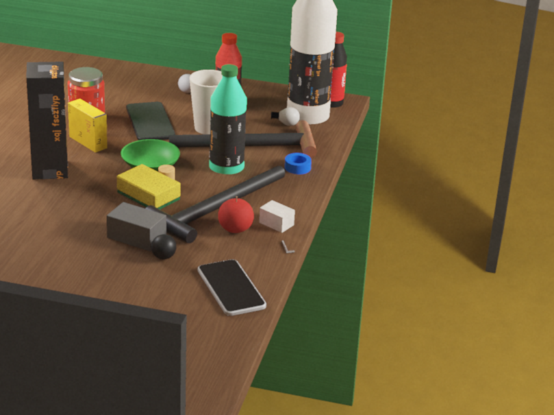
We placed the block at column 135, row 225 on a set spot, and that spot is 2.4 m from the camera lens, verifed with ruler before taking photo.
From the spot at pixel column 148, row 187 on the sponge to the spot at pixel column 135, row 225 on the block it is 0.16 m.
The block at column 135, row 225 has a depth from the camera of 2.4 m.
